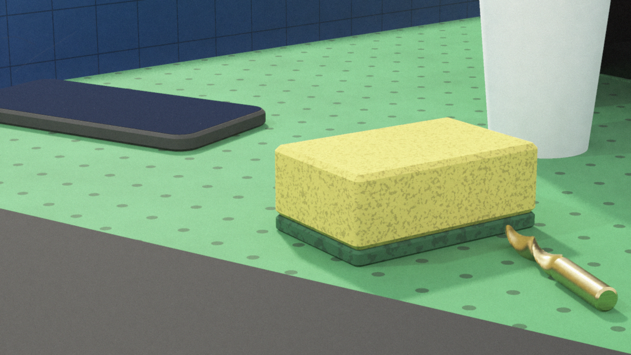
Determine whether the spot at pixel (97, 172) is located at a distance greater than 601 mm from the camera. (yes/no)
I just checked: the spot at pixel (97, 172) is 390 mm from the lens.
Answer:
no
